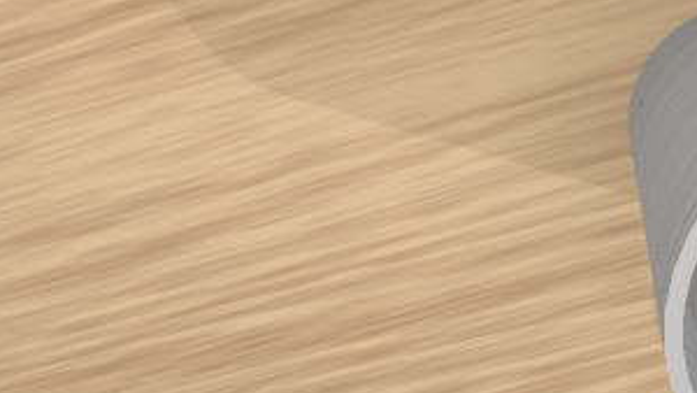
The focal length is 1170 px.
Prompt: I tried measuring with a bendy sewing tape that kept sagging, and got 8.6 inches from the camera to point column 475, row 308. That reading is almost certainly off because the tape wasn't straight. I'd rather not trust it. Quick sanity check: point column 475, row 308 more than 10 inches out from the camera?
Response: Yes.

